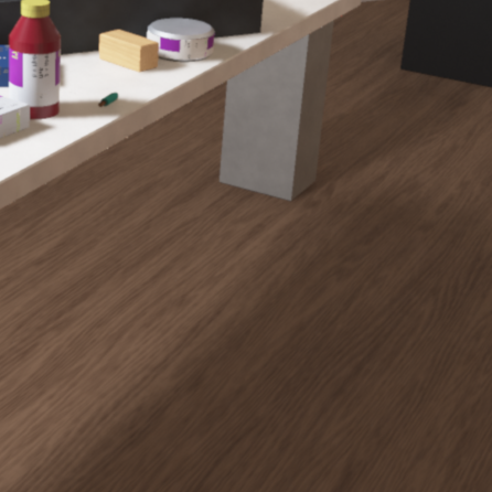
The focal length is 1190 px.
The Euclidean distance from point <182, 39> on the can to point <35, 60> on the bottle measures 0.3 m.
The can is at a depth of 1.5 m.
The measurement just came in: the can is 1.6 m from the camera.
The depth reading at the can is 1.6 m.
